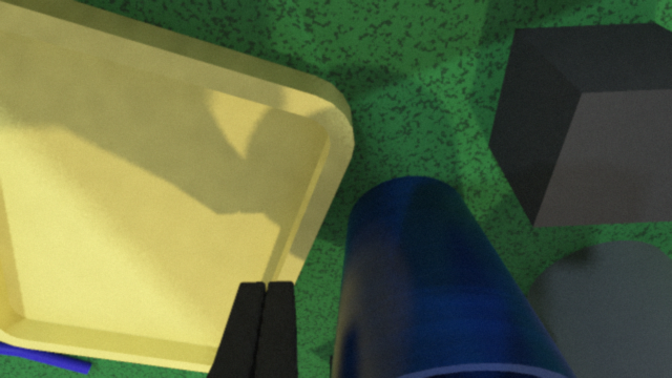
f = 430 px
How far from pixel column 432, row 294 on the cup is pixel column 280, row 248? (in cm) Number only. 8.1
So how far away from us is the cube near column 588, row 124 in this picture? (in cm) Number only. 9.6
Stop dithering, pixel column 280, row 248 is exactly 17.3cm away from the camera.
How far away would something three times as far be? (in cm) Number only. 51.9
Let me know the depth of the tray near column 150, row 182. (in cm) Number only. 15
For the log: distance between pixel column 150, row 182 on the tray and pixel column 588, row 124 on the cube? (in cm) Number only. 13.4
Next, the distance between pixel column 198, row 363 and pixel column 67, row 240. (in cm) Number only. 8.7
